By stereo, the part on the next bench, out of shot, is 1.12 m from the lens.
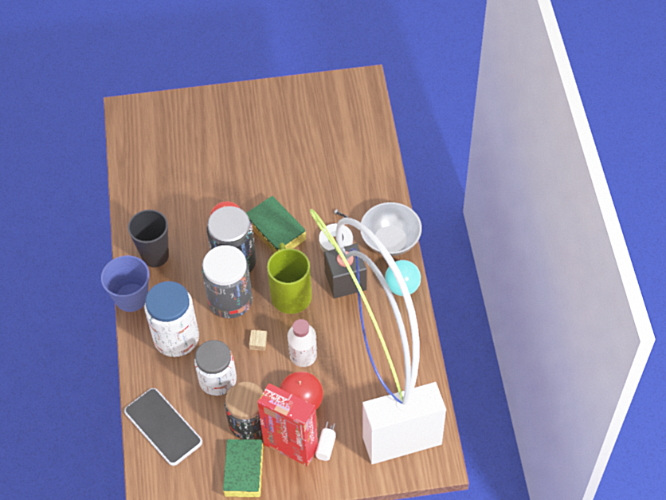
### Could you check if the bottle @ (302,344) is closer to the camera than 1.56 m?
no

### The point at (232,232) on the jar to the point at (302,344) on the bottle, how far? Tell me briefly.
Close to 0.25 m.

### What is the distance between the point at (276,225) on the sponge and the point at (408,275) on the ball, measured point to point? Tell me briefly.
roughly 0.29 m

